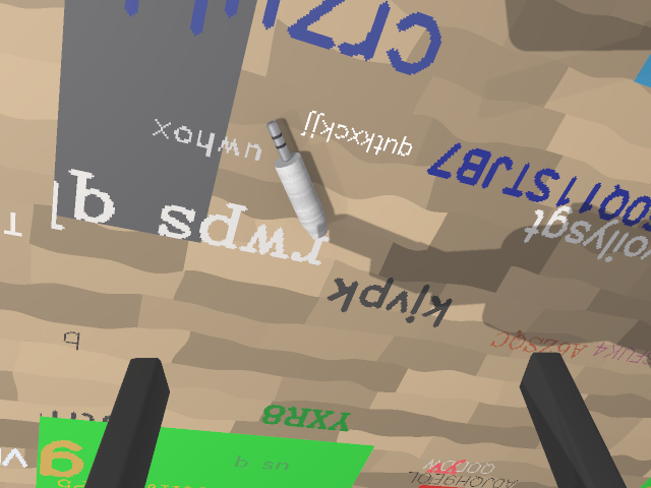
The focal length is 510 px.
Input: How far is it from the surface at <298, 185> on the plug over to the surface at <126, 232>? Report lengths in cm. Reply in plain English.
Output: Somewhere around 6.5 centimetres.
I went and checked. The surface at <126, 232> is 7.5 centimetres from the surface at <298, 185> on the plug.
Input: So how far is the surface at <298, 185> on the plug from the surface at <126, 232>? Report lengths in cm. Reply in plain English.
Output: I get 7.5 centimetres.
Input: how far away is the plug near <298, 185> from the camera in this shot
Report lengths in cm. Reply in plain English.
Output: 19.8 centimetres from the camera.
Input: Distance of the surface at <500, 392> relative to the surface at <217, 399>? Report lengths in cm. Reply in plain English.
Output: 16.4 centimetres
